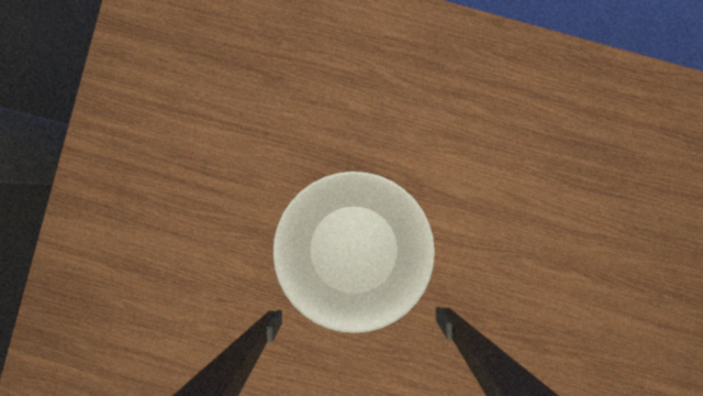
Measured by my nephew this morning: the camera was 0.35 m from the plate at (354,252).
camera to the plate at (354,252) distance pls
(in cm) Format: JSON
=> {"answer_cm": 35}
